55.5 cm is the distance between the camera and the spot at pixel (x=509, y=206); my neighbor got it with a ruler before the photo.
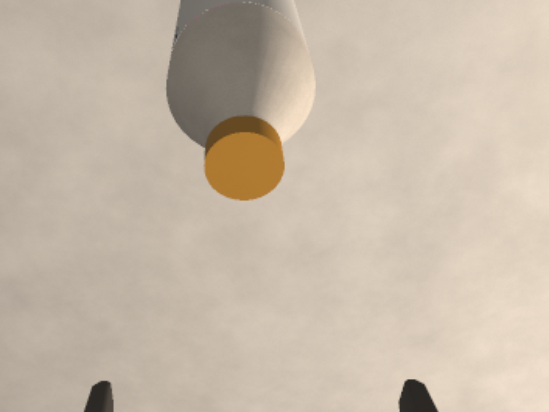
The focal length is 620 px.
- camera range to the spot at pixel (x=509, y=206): 55.5 cm.
